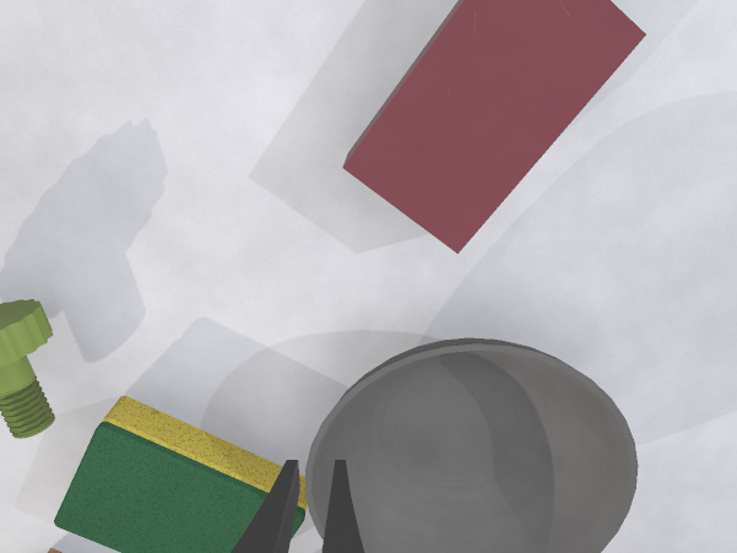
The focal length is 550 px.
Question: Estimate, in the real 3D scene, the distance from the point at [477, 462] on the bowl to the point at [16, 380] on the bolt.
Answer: Around 23.5 cm

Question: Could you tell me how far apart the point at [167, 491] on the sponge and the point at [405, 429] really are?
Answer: Around 12.6 cm

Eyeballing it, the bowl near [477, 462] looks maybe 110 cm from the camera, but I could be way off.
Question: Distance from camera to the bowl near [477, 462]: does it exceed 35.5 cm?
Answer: No

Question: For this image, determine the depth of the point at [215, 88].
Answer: Around 23.7 cm

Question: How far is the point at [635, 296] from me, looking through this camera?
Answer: Around 26.7 cm

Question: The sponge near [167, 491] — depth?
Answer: Around 28 cm

